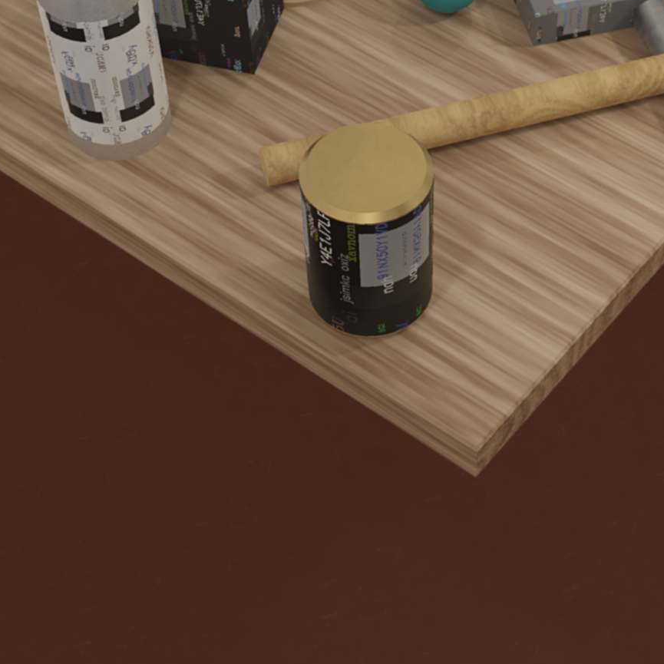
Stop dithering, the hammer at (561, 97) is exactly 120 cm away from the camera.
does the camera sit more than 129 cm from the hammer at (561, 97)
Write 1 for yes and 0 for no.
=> 0
